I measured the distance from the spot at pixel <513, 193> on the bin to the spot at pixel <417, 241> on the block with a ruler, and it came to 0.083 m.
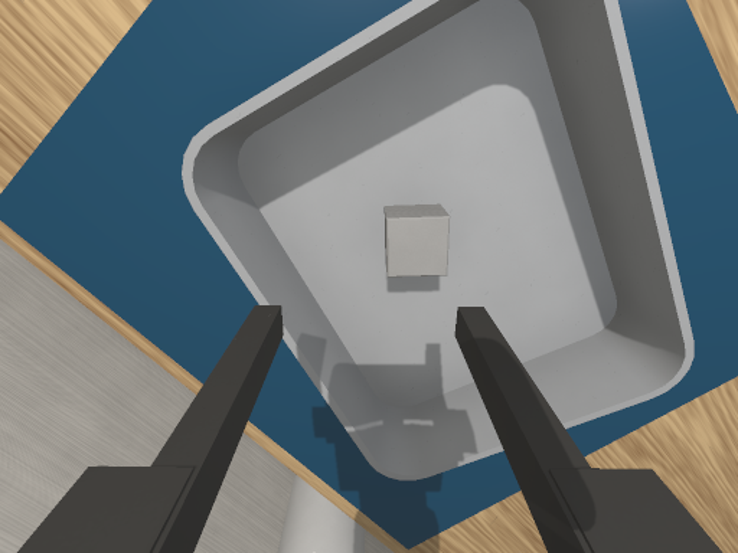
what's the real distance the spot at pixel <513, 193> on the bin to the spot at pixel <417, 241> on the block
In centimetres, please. 8.3
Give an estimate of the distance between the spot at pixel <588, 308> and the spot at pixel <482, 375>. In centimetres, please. 21.9
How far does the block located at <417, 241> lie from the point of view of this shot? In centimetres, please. 23.4
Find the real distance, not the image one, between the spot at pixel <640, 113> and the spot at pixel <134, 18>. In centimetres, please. 28.5
